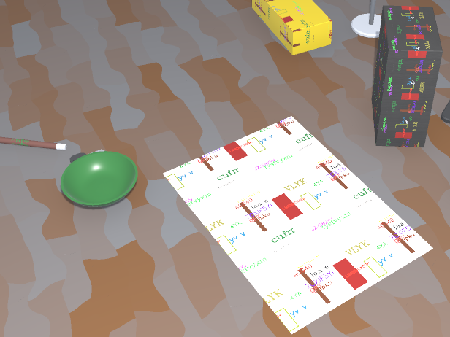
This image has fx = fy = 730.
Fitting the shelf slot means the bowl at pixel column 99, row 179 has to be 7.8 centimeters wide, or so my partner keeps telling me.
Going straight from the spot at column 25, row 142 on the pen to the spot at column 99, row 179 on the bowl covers 13 centimeters.
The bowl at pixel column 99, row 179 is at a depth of 95 centimeters.
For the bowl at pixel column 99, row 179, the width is 9.4 centimeters.
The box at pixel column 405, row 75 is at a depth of 92.7 centimeters.
